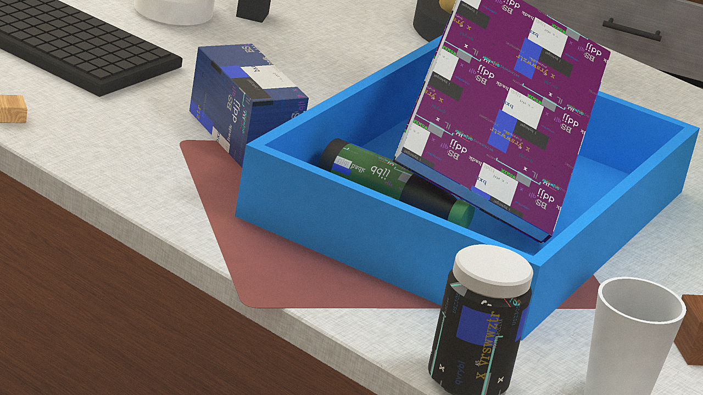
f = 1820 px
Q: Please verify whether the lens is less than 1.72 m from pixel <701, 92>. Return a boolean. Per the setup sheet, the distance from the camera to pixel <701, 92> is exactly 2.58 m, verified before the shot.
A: false
